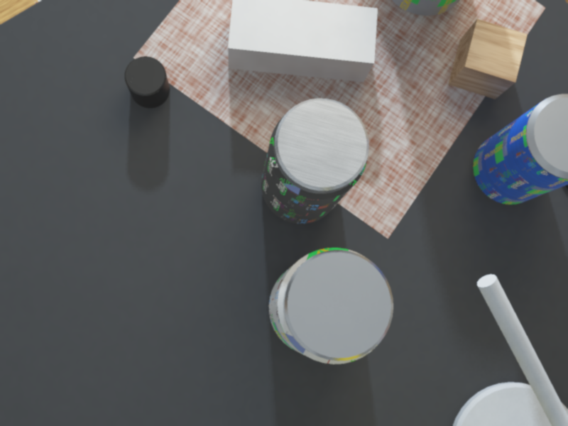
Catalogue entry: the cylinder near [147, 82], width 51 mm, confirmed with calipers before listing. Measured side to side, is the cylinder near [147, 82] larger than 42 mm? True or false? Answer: True.
